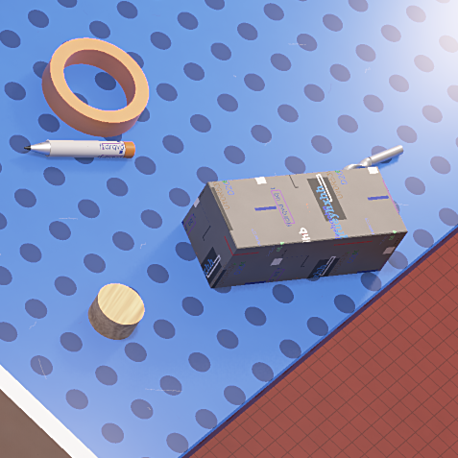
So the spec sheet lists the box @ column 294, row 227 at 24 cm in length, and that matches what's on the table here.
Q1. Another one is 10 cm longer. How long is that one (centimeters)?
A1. 34

